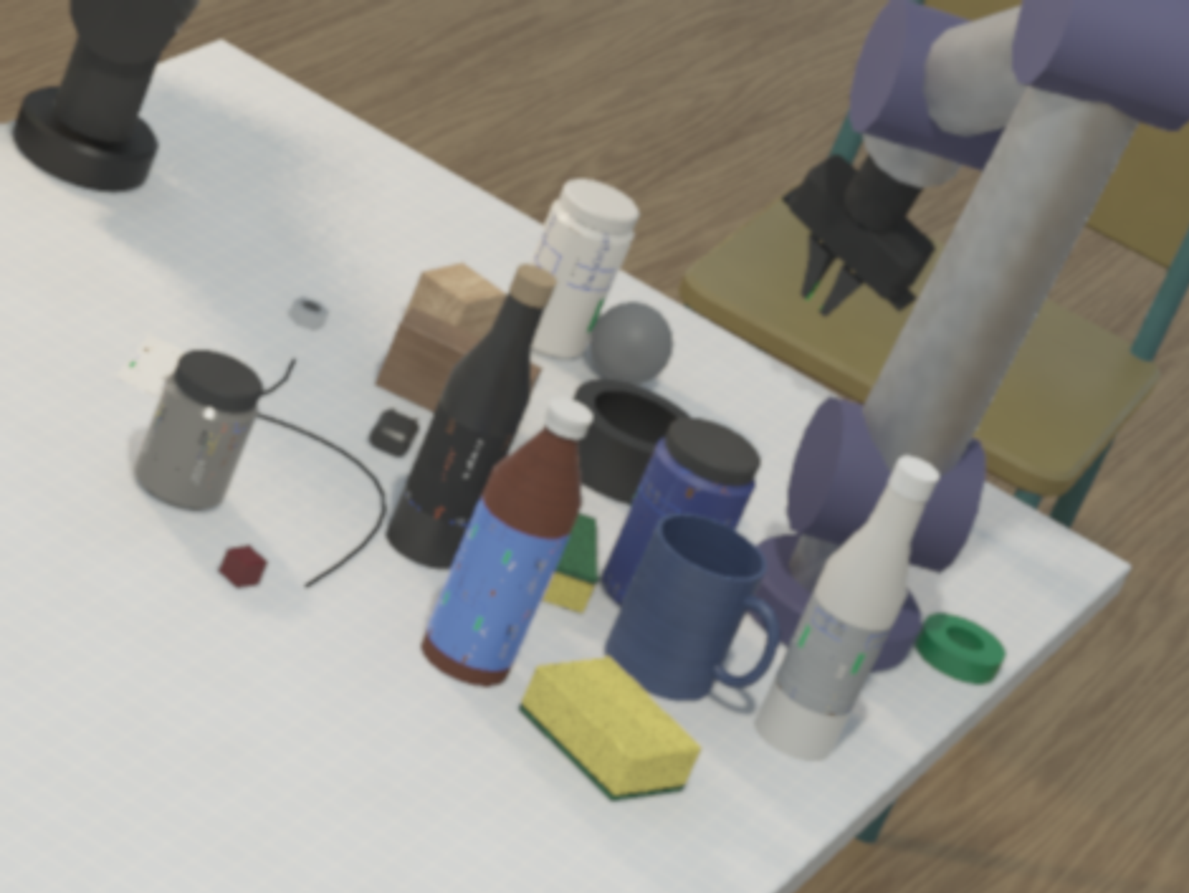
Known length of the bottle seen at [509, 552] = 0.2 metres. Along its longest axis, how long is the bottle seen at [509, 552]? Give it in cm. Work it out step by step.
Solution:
Actual size = 20.0 cm (given)
There's nothing to calculate: the length is 20.0 cm.
